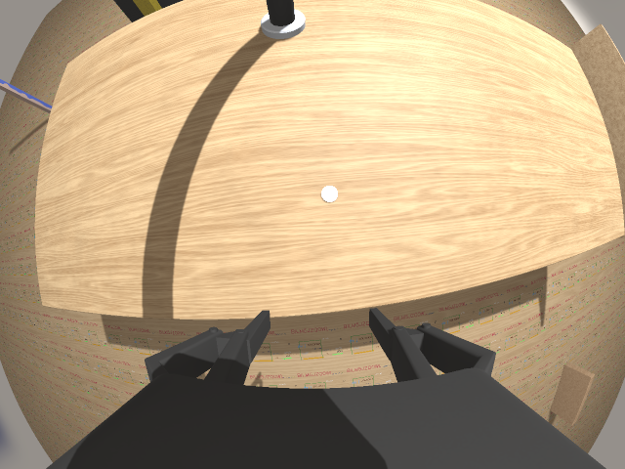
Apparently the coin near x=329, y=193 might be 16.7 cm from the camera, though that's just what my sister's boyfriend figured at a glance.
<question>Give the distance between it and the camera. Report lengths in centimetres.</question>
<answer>36.3 cm from the camera.</answer>
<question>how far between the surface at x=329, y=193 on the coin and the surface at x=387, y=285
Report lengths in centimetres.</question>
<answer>Looks like 16.6 cm.</answer>
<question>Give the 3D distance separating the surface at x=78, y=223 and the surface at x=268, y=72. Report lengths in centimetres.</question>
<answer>That's roughly 51 cm.</answer>
